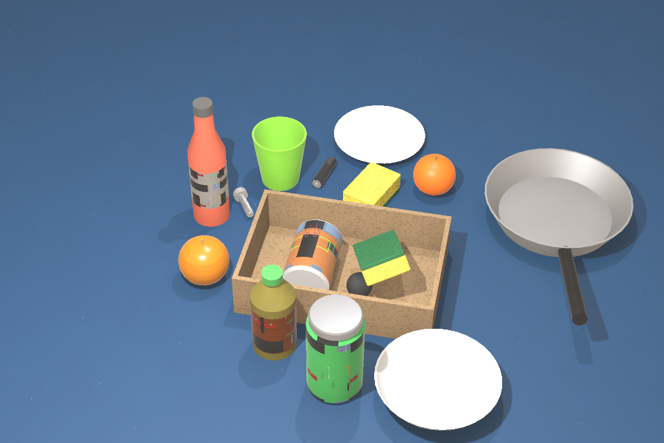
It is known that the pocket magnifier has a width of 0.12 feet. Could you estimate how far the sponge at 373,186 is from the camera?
6.3 feet.

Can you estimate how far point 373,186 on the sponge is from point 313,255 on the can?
0.7 feet.

